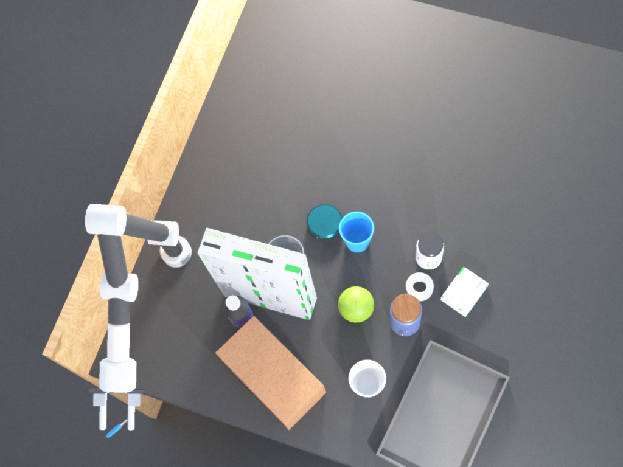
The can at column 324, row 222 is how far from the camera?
In camera coordinates, the can at column 324, row 222 has a depth of 2.11 m.
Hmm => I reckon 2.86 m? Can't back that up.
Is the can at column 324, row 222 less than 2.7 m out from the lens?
yes
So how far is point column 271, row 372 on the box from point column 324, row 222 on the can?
A string stretched from point column 271, row 372 on the box to point column 324, row 222 on the can would measure 0.38 m.
